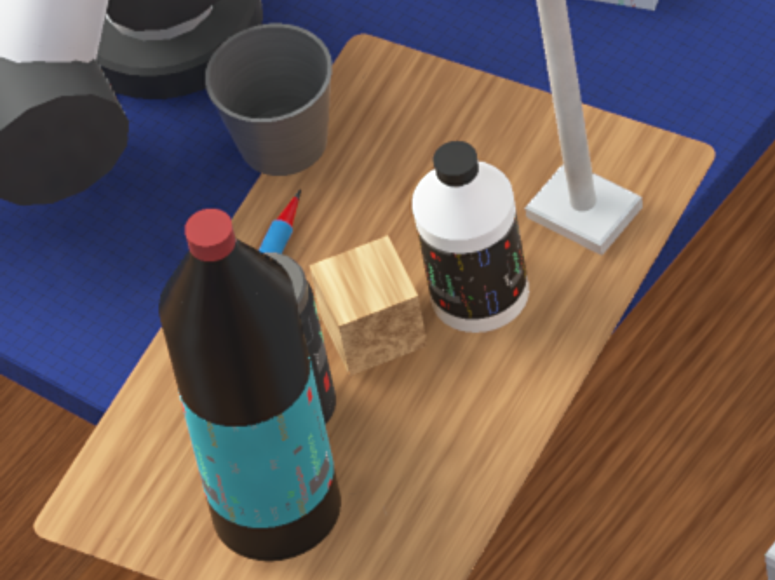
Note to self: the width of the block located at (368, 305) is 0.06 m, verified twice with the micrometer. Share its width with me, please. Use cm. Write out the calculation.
Real size = 6.0 cm (as stated)
No estimate is needed, so the answer is 6.0 cm.
